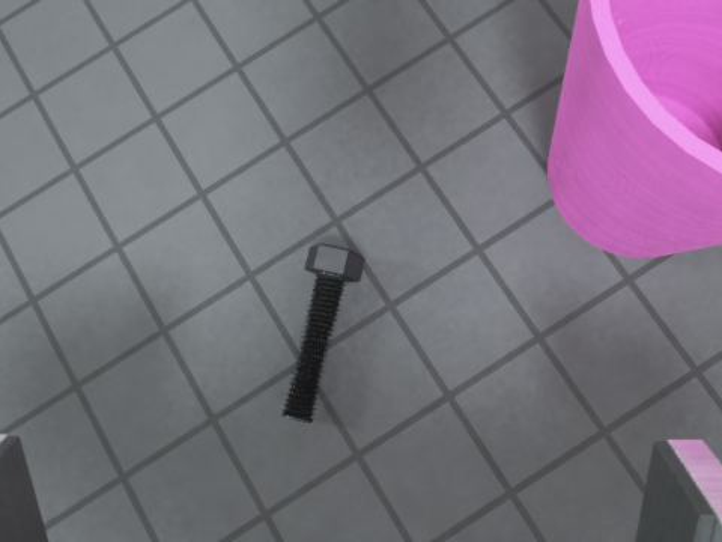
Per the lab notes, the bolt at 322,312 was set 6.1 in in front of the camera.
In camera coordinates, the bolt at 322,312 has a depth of 6.1 in.
